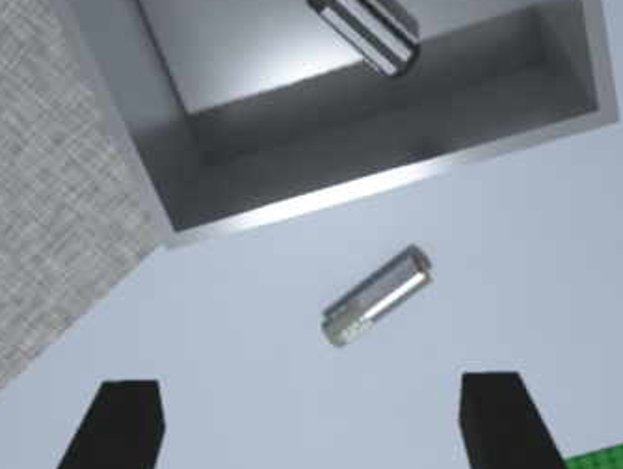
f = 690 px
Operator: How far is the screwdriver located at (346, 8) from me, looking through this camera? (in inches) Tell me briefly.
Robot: Close to 11.6 inches.
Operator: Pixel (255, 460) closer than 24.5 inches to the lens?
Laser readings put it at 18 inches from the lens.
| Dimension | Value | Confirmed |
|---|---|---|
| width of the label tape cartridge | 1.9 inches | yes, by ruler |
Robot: yes
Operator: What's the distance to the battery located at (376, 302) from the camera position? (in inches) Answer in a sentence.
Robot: The depth is 14.9 inches.
